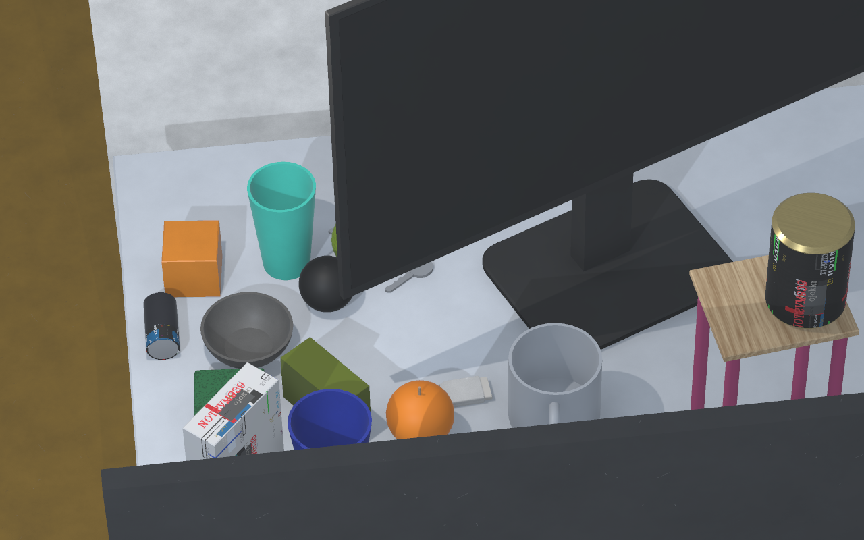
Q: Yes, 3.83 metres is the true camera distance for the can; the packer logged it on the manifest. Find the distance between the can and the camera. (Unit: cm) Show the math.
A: Distance from the camera = 383.0 cm (given)
Answer: 383.0 cm
